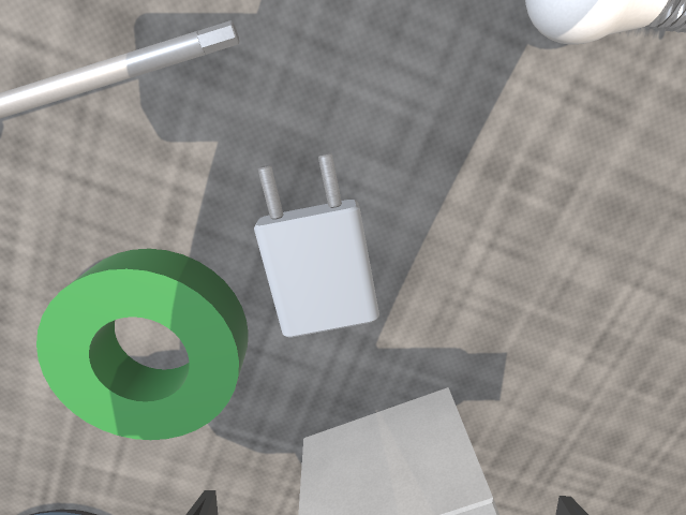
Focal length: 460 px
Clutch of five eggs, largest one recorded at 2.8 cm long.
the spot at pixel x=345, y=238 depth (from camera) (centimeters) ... 14.3
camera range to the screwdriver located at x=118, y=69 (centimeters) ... 12.7
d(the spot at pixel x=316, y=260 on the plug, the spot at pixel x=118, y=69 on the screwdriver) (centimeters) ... 7.7
